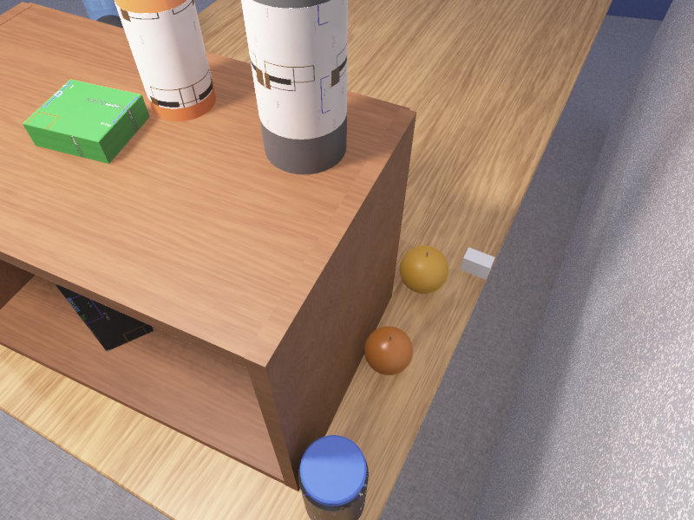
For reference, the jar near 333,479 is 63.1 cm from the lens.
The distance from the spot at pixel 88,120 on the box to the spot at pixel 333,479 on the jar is 49.7 cm.
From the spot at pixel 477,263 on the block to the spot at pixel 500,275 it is 117.8 cm.
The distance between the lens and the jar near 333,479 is 63.1 cm.
